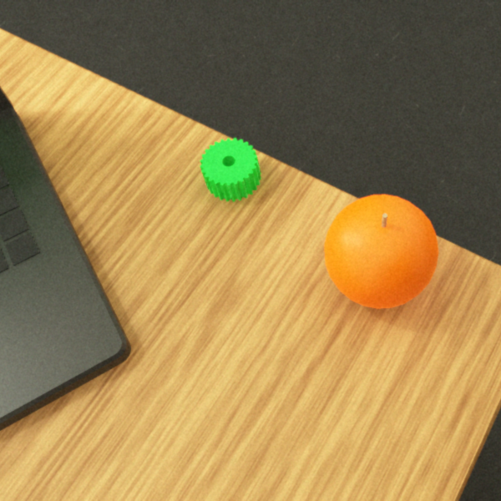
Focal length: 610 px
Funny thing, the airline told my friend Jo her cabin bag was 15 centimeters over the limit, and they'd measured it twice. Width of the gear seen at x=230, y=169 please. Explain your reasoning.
Distance: about 37.8 cm
Endpoints: (204, 178), (257, 160)
Span in the image = sqrt((257 - 204)^2 + (178 - 160)^2) = 56 px
True span = distance * span in the image / focal length = 37.8 * 56 / 610 = 3.5 cm
